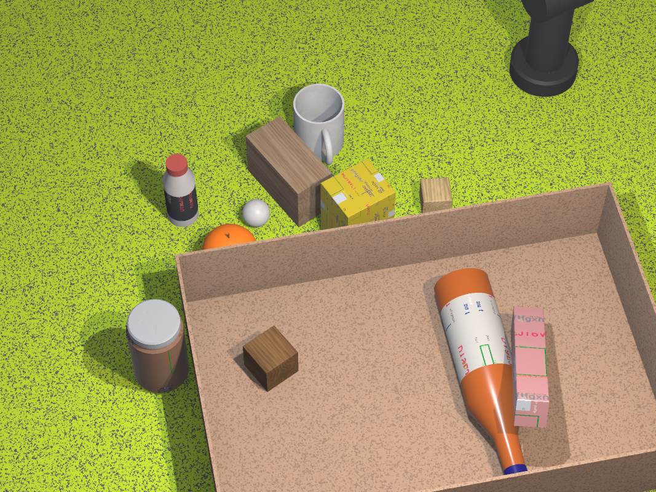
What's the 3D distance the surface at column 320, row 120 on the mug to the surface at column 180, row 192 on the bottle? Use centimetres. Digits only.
28
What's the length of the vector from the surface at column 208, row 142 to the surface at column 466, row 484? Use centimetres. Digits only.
71
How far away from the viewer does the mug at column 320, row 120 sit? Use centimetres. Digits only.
243
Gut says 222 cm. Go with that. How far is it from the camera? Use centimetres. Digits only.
243
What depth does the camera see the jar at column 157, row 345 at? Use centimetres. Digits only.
208
